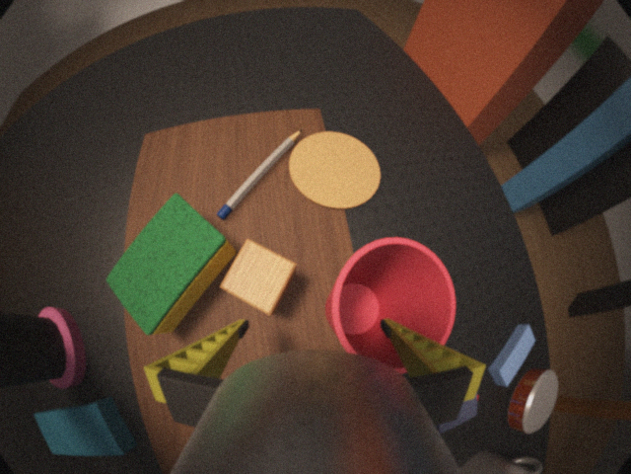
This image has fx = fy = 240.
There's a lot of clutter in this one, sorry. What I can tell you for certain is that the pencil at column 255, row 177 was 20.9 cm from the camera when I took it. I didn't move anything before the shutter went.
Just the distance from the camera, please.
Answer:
20.9 cm
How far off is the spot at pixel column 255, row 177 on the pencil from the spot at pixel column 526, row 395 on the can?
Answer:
38.1 cm
